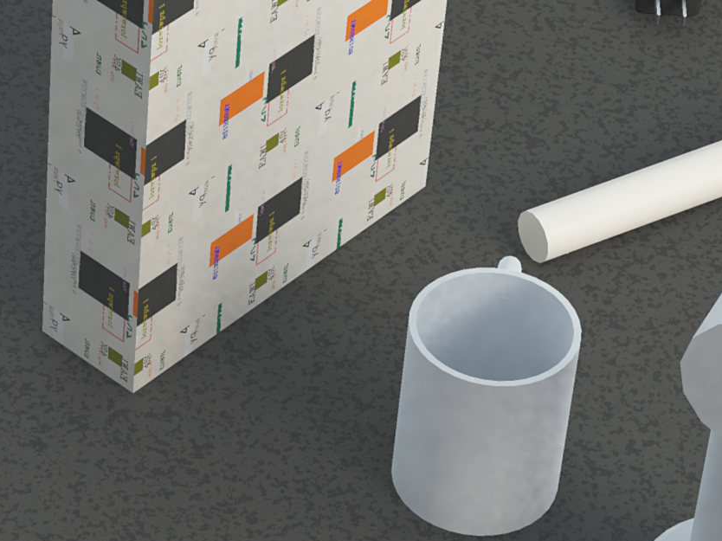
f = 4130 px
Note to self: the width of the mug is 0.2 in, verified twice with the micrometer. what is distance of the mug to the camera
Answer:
around 5.6ft
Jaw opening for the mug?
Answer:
That 0.2 in doesn't fit this picture. I'd estimate 0.2ft.
